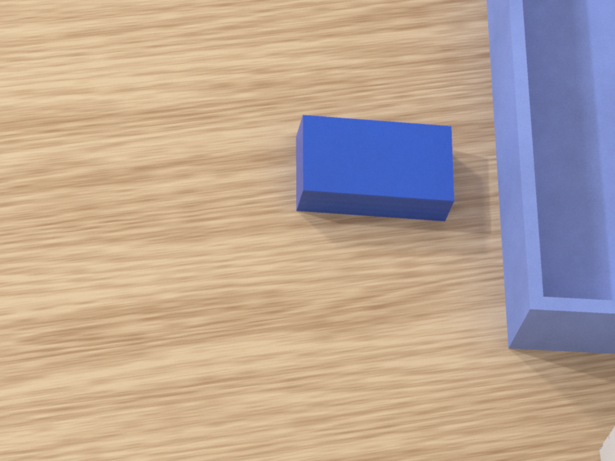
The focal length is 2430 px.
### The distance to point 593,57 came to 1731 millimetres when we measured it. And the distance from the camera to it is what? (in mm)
1731

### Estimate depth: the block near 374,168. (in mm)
1631

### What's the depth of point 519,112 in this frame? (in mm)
1632

